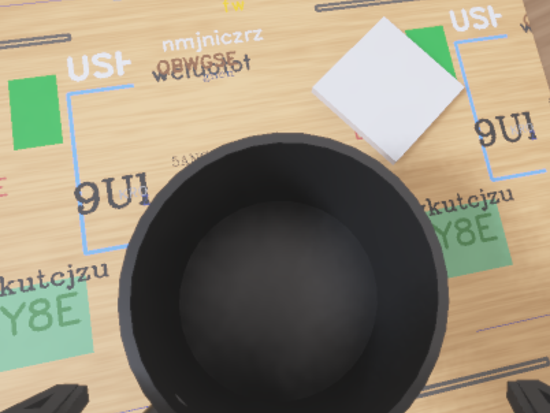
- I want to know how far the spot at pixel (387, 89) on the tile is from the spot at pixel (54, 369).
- ~180 millimeters
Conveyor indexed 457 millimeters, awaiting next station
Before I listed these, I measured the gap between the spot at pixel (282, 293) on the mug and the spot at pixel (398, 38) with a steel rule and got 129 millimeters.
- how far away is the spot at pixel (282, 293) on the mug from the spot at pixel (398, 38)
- 129 millimeters
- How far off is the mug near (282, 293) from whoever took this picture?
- ~228 millimeters
